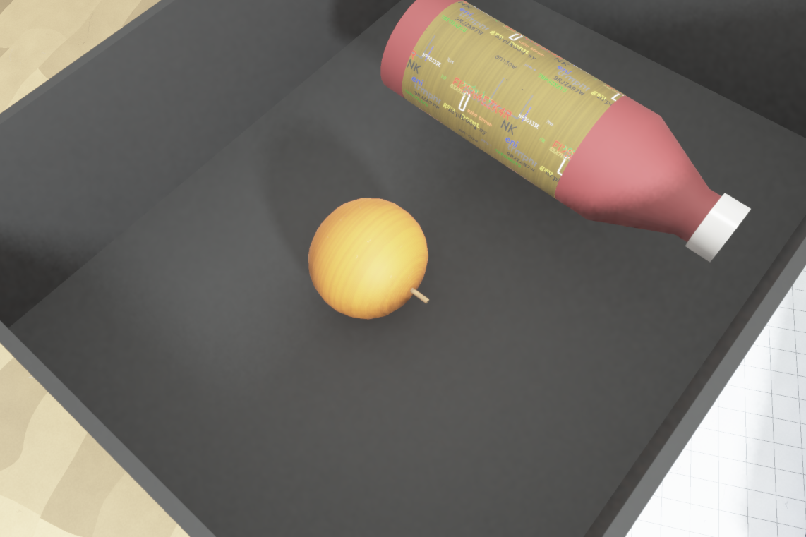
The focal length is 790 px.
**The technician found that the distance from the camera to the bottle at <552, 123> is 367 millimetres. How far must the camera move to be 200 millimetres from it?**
167 millimetres

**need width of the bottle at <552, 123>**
Around 58 millimetres

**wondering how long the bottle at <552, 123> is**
Around 187 millimetres

